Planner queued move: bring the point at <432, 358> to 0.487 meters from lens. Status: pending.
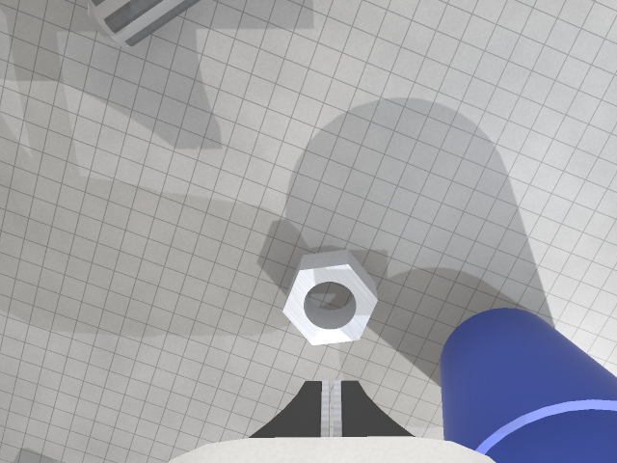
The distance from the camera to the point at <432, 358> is 0.226 meters.
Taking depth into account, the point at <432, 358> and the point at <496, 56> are 0.125 meters apart.
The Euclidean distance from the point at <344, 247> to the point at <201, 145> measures 0.068 meters.
